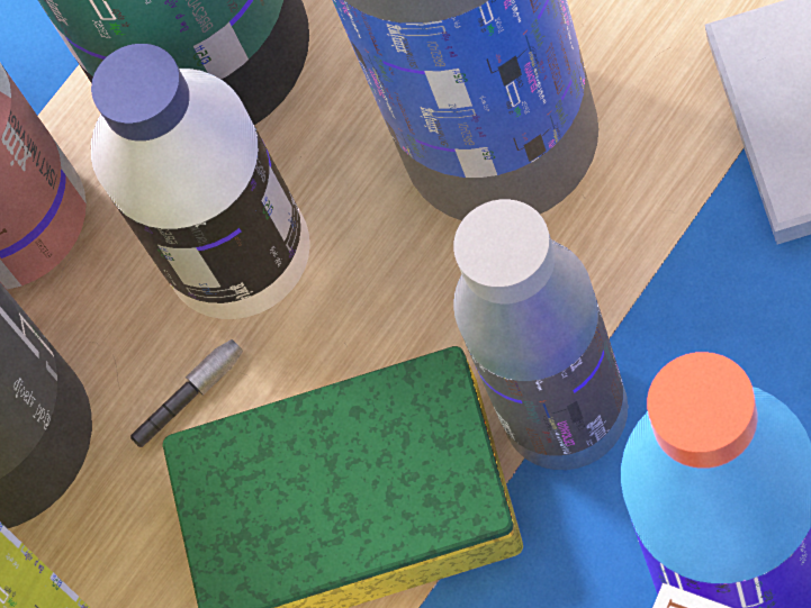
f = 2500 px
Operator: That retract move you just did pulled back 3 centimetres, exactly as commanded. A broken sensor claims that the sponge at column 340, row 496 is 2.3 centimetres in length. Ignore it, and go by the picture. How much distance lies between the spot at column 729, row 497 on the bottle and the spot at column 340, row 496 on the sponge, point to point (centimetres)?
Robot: Somewhere around 19.8 centimetres.
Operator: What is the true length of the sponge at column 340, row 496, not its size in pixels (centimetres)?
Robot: Roughly 11.3 centimetres.
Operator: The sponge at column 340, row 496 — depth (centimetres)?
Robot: Looks like 87 centimetres.
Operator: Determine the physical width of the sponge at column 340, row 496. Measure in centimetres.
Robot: That'd be about 7.7 centimetres.
